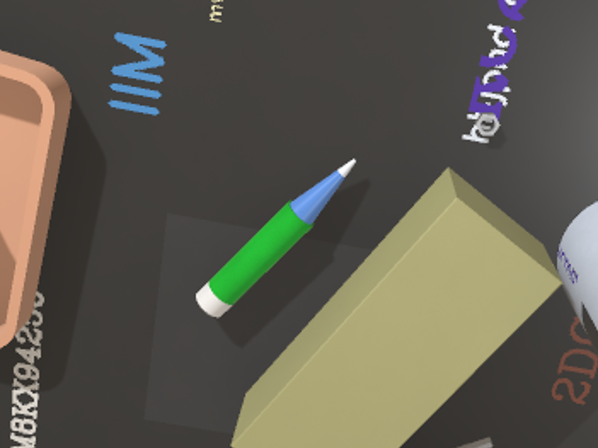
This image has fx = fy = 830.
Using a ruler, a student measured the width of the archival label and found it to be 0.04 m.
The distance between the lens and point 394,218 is 0.4 m.
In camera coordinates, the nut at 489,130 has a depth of 0.38 m.
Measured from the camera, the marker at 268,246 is 0.39 m away.
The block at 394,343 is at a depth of 0.37 m.
